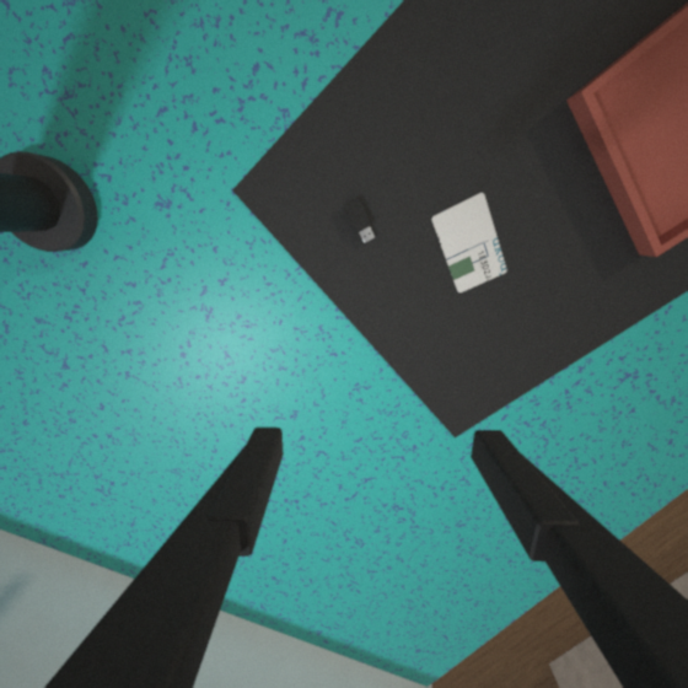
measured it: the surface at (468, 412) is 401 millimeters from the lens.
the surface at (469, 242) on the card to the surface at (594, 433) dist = 305 millimeters
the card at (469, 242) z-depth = 327 millimeters
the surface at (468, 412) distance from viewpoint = 401 millimeters
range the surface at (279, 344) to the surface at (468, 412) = 251 millimeters
